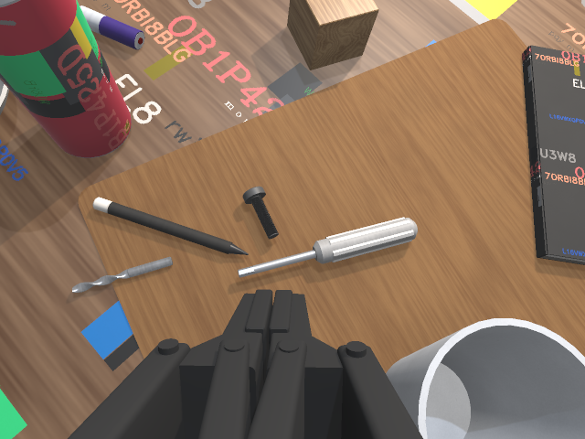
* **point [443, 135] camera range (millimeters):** 319
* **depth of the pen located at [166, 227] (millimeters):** 265
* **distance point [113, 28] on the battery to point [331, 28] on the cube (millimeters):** 160
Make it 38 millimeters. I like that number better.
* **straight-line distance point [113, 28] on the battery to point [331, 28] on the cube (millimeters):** 160
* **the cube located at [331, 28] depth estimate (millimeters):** 291
